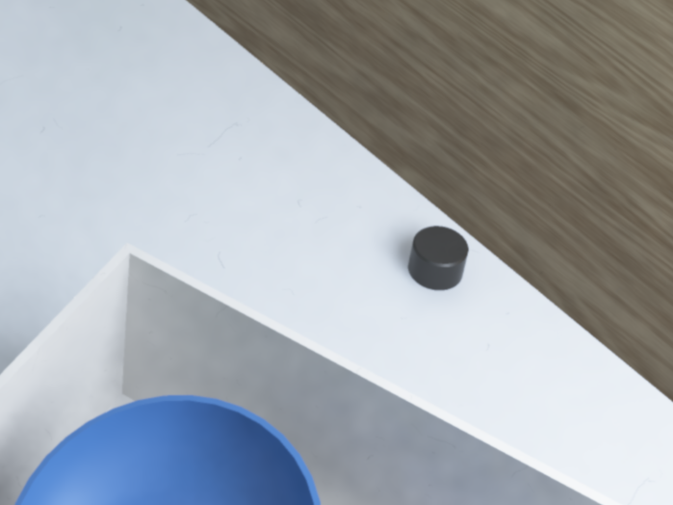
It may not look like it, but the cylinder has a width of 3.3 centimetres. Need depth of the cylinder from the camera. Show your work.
True size = 3.3 cm (from the question)
Opposite edges: (410, 252), (465, 264)
Apparent size = √((465 - 410)² + (264 - 252)²) = 56 px
Focal length ≈ 1870 px
Distance from the camera = focal length × true size / apparent size = 1870 × 3.3 / 56 = 110.2 cm
